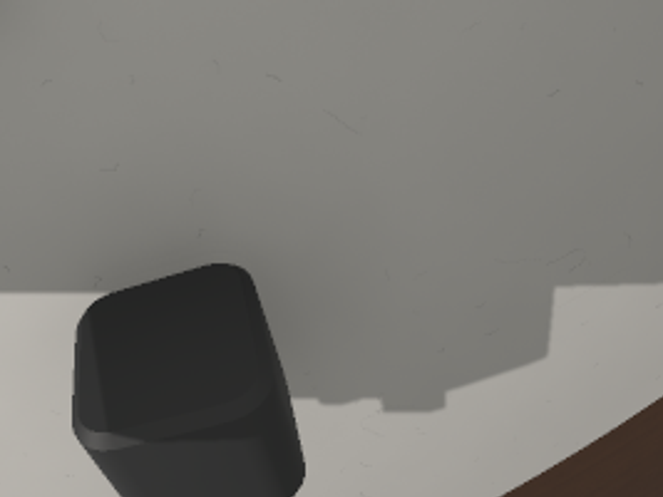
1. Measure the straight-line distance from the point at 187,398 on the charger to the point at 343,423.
91 millimeters.
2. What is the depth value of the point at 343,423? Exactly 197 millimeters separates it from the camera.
197 millimeters.
